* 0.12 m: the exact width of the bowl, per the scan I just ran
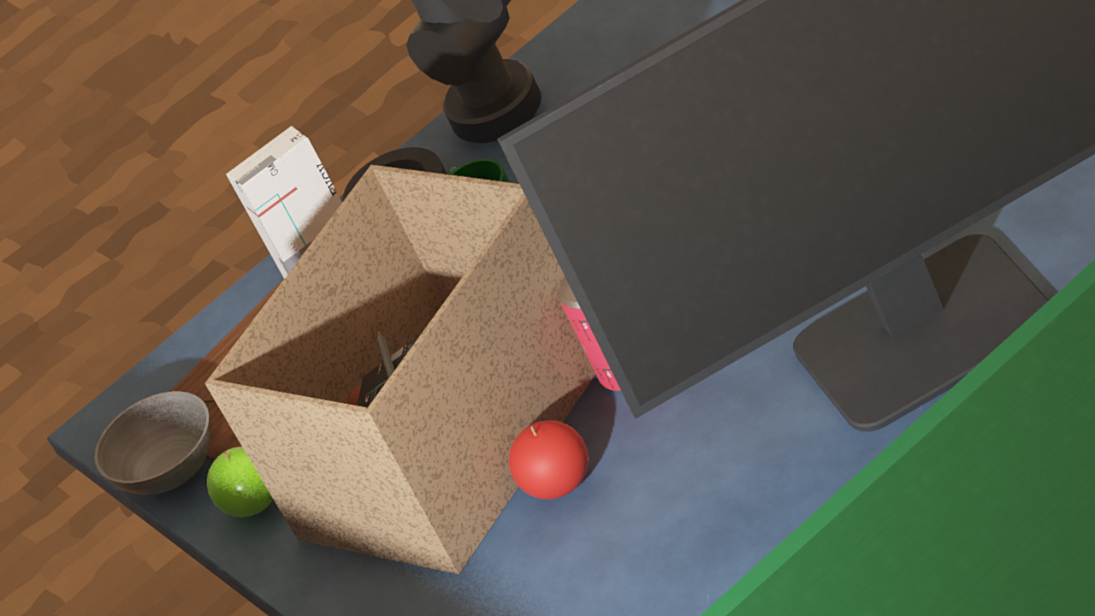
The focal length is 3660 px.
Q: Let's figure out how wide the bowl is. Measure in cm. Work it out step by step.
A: True span = 12.0 cm (from the question)
So the width is 12.0 cm.
